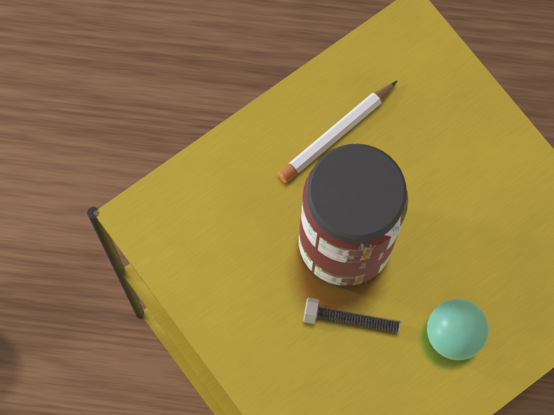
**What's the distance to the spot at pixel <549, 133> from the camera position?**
145 cm

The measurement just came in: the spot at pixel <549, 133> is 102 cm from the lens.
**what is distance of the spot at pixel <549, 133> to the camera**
102 cm

